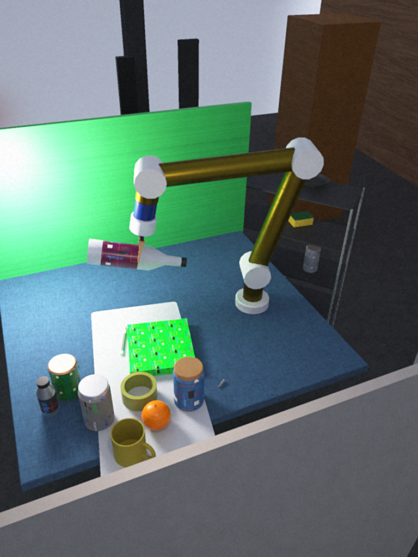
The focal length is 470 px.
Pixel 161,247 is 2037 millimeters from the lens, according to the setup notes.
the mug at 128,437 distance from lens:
1247 millimeters
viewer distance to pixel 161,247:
2037 millimeters
